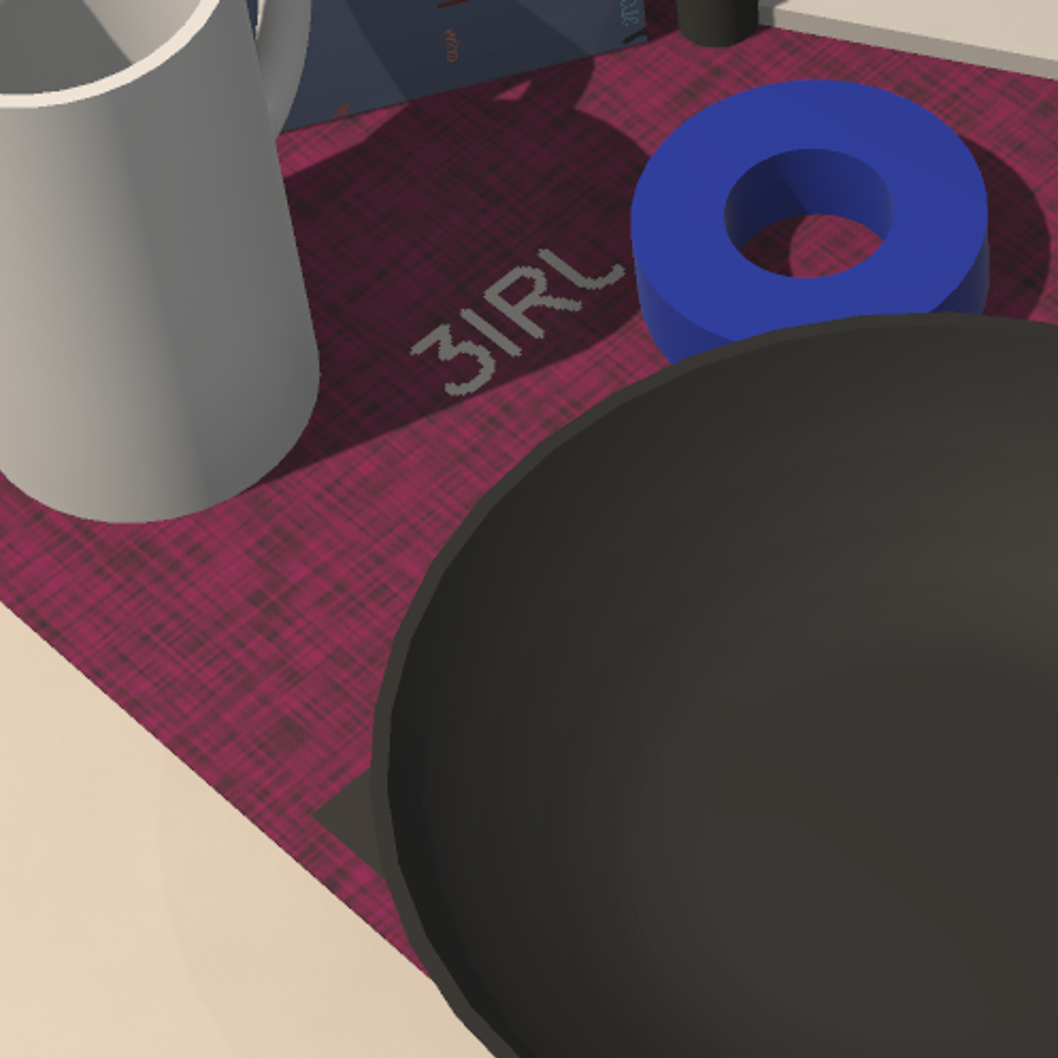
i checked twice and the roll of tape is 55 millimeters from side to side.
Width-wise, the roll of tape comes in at 55 millimeters.
